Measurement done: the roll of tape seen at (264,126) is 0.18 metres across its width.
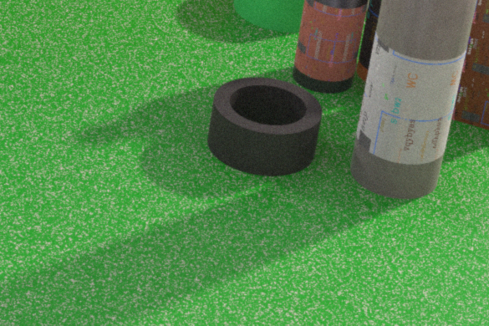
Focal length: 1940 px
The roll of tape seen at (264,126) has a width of 0.18 metres.
